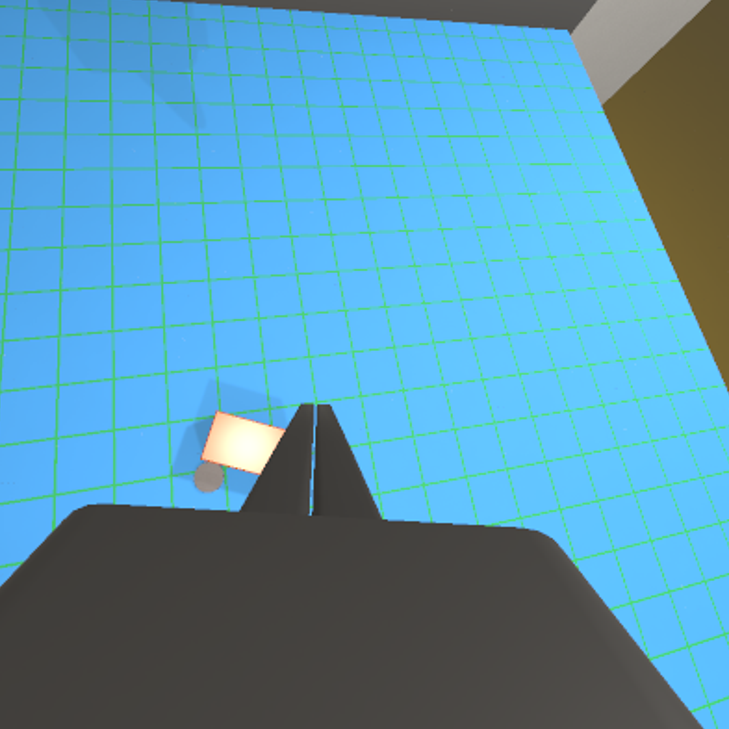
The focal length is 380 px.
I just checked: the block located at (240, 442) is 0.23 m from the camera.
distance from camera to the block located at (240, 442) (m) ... 0.23
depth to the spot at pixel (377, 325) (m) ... 0.298
